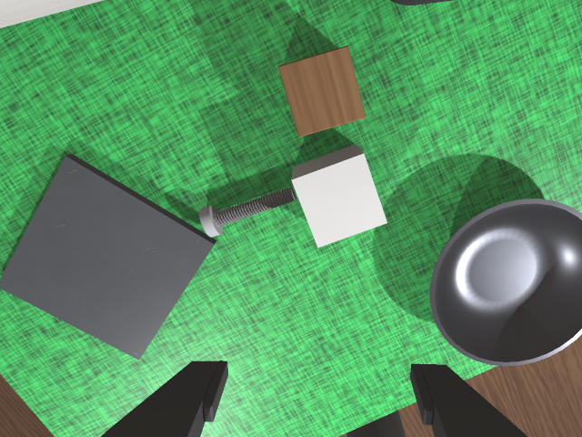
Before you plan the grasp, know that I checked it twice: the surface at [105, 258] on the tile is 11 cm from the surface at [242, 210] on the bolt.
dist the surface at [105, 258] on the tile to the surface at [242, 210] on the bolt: 11 cm
